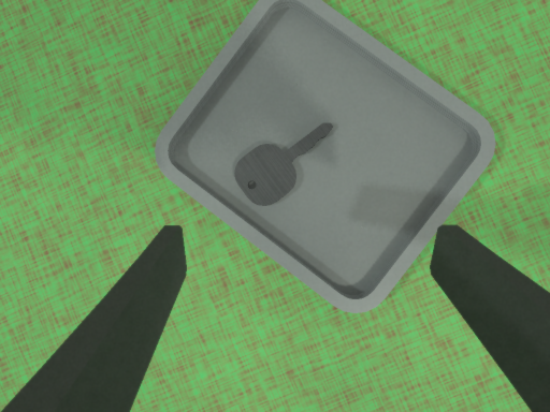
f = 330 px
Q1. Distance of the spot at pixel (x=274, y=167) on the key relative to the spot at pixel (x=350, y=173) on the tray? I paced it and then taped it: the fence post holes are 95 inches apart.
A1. 1.4 inches

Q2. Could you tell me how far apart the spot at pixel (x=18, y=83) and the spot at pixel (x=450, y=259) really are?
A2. 8.3 inches

